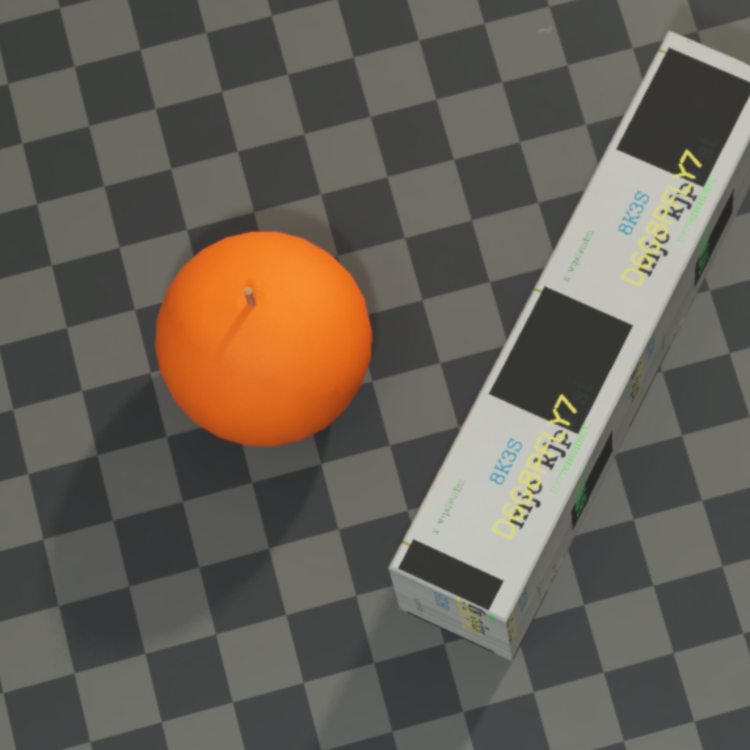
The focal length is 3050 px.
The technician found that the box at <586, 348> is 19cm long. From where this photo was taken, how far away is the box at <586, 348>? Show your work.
True size = 19.0 cm (from the question)
Opposite edges: (443, 629), (729, 58)
Size in the image = sqrt((729 - 443)^2 + (629 - 58)^2) = 639 px
Distance from the camera = focal length * true size / size in the image = 3050 * 19.0 / 639 = 90.7 cm
